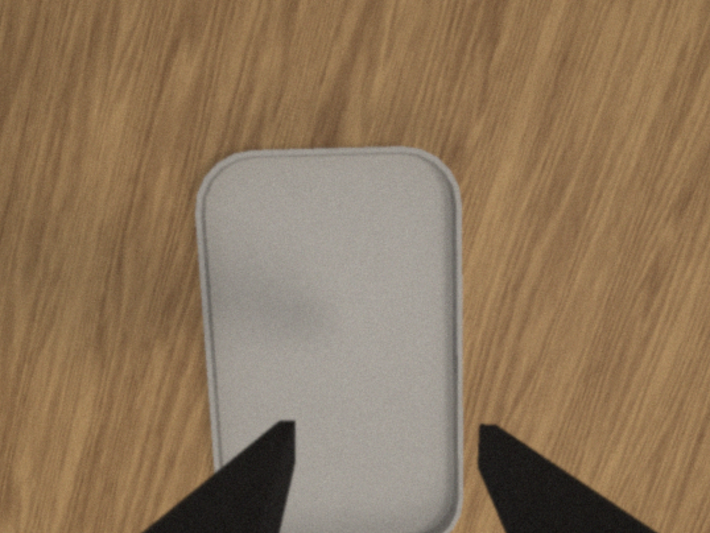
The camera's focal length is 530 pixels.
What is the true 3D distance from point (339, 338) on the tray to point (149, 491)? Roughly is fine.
Around 12cm, point to point.
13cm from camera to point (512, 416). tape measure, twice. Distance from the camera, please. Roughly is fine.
It's 13cm, as stated.
